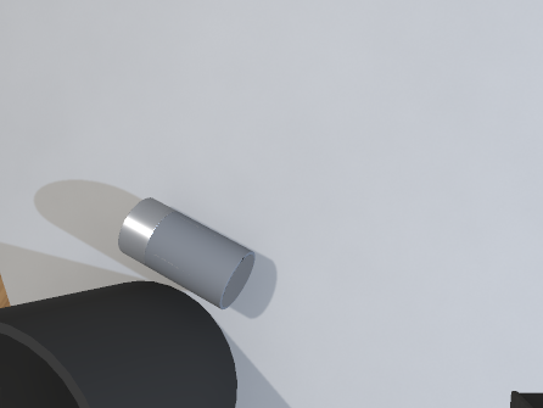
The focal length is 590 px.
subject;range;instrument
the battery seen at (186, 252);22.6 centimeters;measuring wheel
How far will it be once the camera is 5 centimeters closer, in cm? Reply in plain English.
That would be 17.6 centimeters.
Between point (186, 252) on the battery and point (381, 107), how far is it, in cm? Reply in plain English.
Straight line: 9.3 centimeters.
